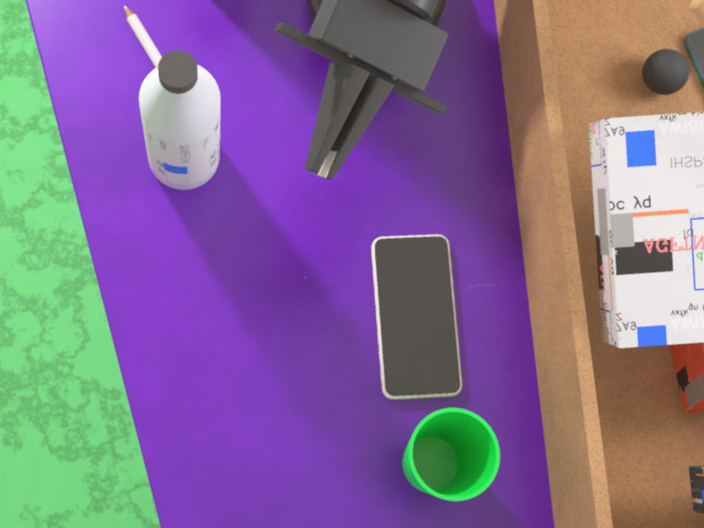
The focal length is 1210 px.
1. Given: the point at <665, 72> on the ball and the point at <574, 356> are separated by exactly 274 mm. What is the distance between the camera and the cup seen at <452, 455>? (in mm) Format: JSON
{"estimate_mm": 933}
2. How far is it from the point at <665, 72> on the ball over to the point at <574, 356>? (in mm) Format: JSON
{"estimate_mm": 274}
